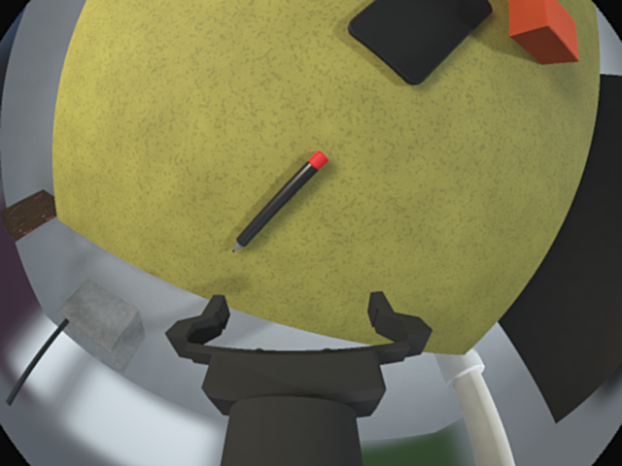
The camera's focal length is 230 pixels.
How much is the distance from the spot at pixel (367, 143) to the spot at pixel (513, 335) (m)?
0.672 m
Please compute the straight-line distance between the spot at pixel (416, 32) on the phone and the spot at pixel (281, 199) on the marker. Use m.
0.185 m
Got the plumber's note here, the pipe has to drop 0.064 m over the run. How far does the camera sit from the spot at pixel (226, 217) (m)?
0.203 m
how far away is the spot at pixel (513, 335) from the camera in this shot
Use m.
0.405 m
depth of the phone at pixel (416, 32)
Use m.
0.118 m
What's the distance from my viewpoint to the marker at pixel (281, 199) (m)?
0.182 m
